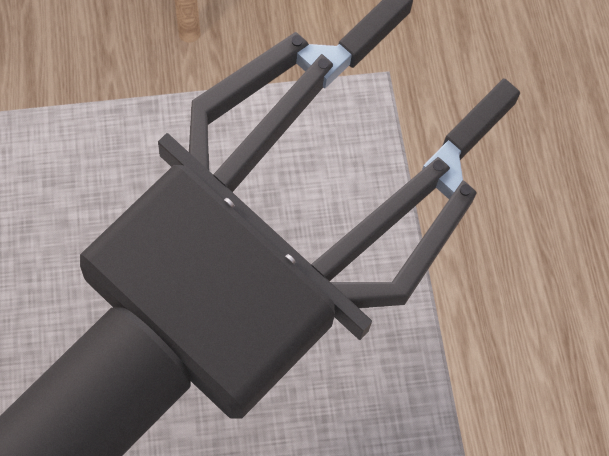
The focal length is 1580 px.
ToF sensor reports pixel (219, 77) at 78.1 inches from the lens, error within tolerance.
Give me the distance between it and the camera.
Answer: 78.1 inches.
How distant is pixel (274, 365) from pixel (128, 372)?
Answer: I get 2.2 inches.
